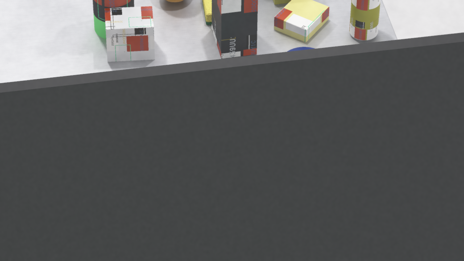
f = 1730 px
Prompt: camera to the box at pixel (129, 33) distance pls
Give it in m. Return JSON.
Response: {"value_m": 3.11}

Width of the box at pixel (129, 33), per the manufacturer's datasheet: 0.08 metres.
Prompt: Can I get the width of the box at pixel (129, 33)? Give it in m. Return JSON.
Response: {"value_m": 0.08}

